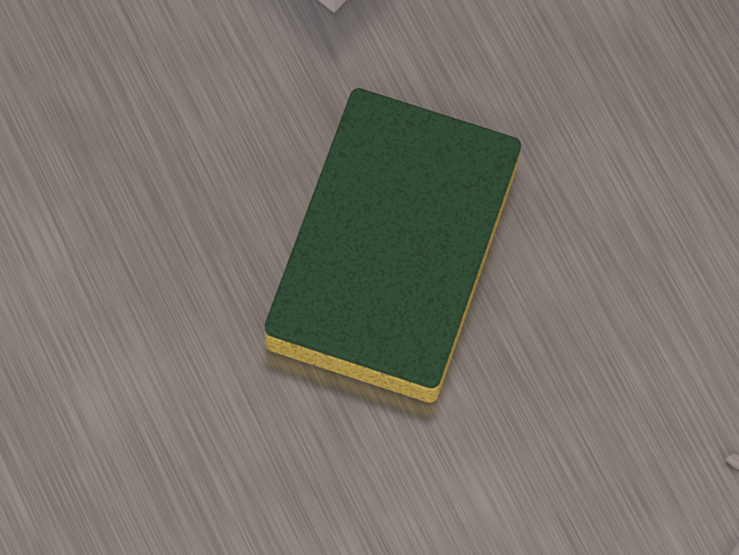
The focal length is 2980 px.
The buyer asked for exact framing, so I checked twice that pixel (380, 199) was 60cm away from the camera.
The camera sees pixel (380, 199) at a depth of 60cm.
